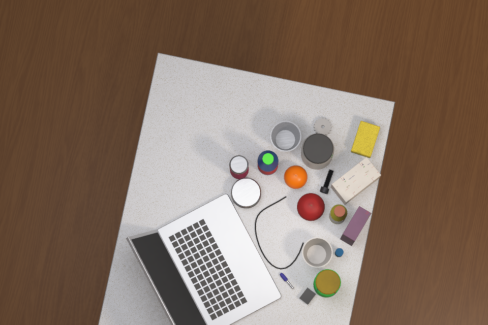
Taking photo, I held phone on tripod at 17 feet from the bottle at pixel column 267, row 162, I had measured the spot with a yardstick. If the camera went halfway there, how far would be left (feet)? Going by the figure you gave, it's 8.5 feet.
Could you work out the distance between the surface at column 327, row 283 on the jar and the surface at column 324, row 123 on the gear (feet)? I get 1.5 feet.
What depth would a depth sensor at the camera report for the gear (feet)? That's 17.5 feet.
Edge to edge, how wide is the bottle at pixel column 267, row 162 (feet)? 0.2 feet wide.
